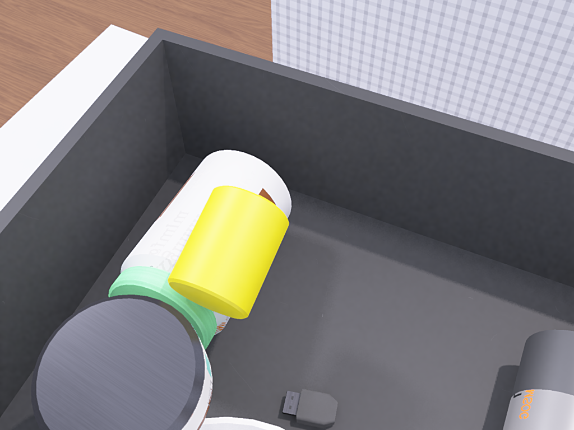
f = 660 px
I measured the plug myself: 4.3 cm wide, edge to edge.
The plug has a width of 4.3 cm.
